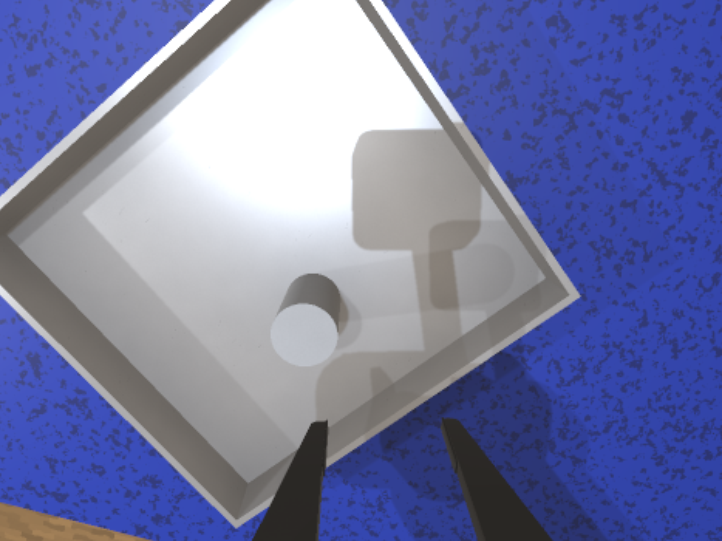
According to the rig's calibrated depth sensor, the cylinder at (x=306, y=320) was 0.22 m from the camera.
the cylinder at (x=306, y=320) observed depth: 0.22 m
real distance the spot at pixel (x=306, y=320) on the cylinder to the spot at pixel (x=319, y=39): 0.13 m
